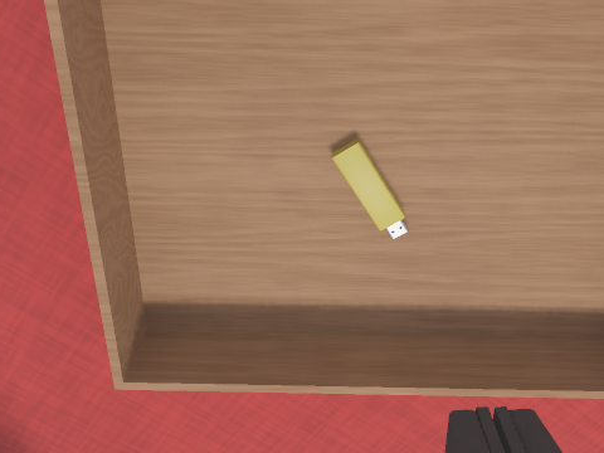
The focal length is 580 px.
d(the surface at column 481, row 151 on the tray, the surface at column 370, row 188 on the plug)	4.6 centimetres
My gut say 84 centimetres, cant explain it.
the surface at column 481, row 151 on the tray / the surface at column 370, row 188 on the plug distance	4.6 centimetres
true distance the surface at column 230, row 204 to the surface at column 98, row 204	5.4 centimetres
